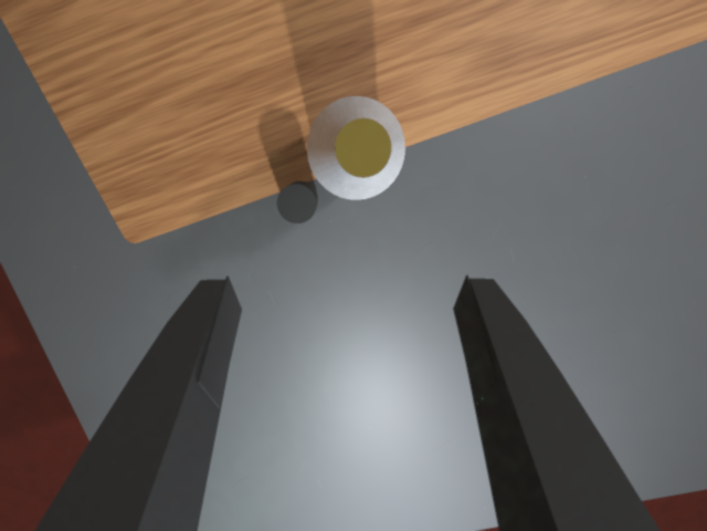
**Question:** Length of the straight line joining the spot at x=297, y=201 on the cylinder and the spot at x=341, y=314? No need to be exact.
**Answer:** It's about 0.15 meters.

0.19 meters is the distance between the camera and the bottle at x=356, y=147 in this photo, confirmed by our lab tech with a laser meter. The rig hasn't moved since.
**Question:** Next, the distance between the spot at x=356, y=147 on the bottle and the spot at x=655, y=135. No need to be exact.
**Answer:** It comes to 0.4 meters.

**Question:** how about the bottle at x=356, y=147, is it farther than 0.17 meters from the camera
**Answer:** yes

